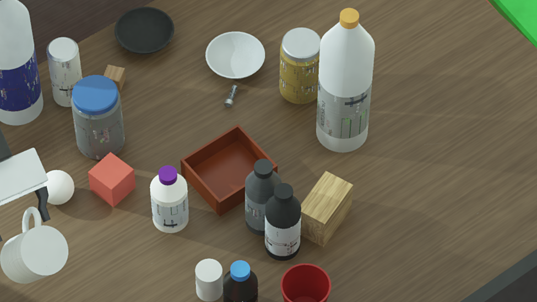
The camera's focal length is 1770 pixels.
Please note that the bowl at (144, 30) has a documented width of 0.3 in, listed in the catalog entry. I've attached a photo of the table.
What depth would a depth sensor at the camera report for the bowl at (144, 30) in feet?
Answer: 10.3 feet
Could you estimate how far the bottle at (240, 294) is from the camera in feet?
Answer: 8.9 feet
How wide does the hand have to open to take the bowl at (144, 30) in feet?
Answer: 0.3 in can't be right. It looks like about 0.3 feet.
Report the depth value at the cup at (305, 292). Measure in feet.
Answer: 9.2 feet
